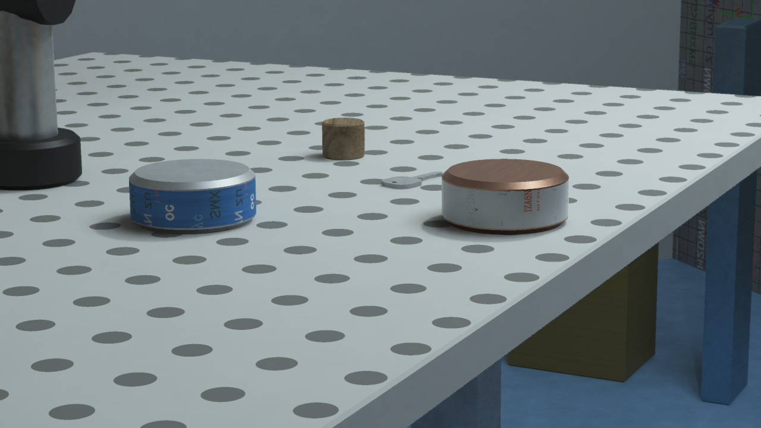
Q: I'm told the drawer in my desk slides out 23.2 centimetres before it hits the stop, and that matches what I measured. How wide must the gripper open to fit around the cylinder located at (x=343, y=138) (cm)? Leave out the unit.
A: 3.3
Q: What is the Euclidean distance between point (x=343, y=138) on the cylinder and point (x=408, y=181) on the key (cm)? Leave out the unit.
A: 10.8
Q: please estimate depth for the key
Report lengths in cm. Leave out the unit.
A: 122.3
